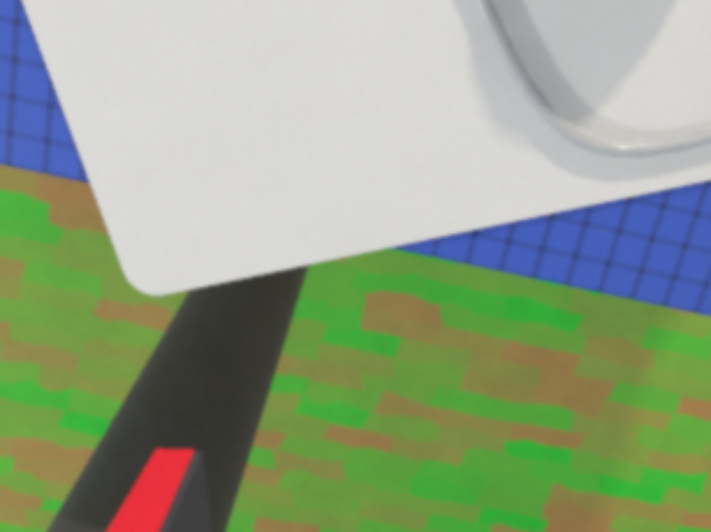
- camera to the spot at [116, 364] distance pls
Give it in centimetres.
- Depth: 133.5 cm.
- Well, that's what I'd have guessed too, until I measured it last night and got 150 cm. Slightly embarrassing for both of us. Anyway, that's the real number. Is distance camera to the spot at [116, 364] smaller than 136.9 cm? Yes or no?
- no
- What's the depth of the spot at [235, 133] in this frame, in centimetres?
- That's 36.6 cm.
